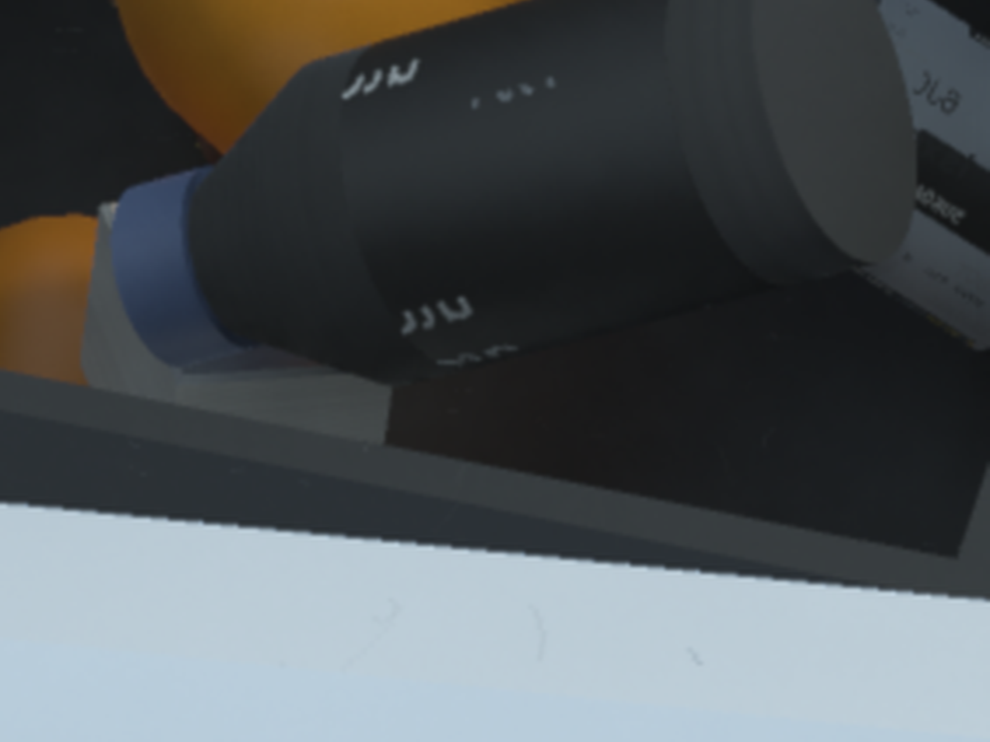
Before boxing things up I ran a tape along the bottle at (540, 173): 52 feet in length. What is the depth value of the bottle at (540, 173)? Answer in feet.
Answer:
4.5 feet
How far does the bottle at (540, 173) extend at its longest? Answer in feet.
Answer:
That 52 feet doesn't fit this picture. I'd estimate 0.4 feet.
